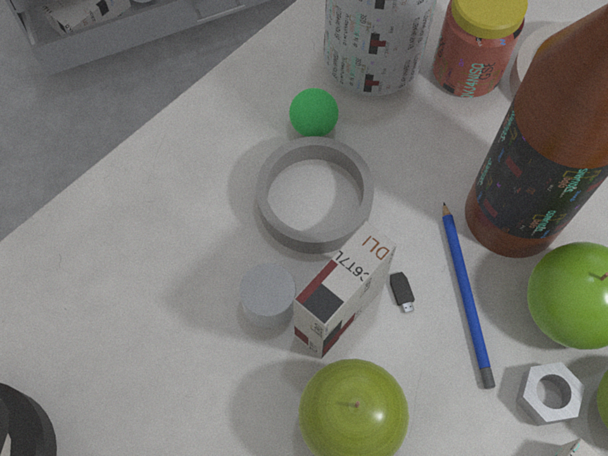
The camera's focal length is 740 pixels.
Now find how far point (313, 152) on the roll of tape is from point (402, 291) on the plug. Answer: approx. 134 mm
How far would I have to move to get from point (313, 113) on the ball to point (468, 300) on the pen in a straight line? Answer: approx. 187 mm
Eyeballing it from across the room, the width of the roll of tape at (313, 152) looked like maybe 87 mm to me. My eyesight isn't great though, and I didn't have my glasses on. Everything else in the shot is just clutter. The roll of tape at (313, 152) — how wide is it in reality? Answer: approx. 90 mm
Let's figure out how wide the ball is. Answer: approx. 40 mm
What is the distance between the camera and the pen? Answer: approx. 553 mm
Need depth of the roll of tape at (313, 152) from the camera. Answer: approx. 598 mm
